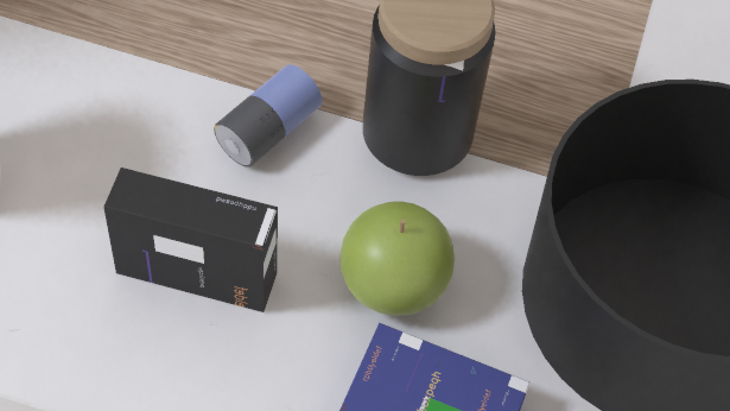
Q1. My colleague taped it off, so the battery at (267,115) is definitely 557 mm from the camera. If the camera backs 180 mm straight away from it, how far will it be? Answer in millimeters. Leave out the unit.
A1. 737

